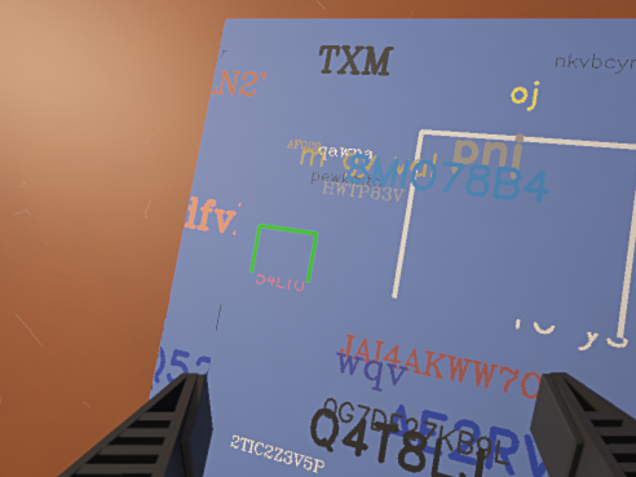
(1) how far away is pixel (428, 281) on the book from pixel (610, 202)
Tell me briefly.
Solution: Roughly 50 mm in a straight line.
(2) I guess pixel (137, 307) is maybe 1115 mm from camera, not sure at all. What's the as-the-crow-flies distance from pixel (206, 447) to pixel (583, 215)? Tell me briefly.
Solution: Around 107 mm, point to point.
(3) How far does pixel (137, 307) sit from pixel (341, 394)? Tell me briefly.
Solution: Just about 84 mm.
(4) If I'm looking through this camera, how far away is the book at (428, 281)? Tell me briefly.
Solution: Estimated at 162 mm.
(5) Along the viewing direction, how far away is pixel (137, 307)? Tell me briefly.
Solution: That's 209 mm.
